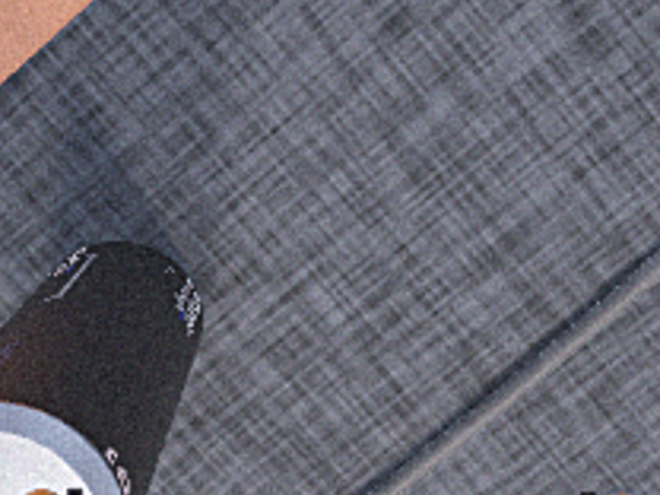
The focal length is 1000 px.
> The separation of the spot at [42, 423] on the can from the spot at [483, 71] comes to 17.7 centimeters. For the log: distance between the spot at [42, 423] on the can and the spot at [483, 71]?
17.7 centimeters.
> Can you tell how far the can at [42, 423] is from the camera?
19.8 centimeters.
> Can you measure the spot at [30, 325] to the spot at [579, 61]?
18.1 centimeters.
